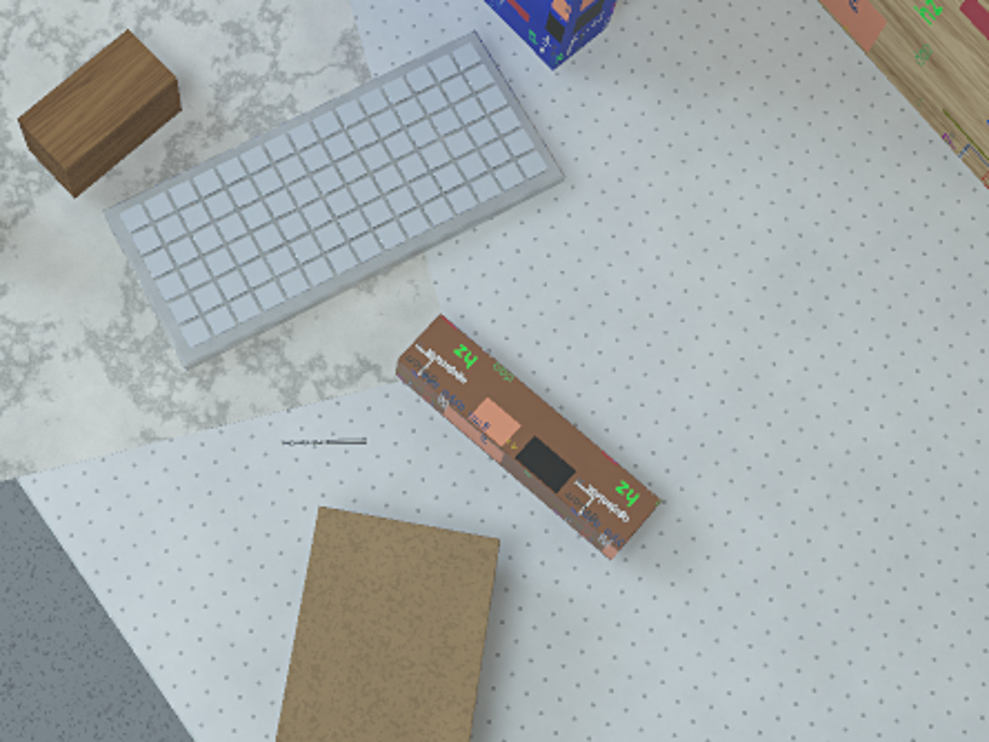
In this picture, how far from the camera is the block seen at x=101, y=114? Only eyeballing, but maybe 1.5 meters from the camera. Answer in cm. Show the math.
Physical size ≈ 11.0 cm
Endpoints: (40, 163), (162, 62)
Size in pixels = √((162 - 40)² + (163 - 62)²) = 158 px
Focal length ≈ 1900 px
Depth = focal length × physical size / size in pixels = 1900 × 11.0 / 158 = 132.3 cm
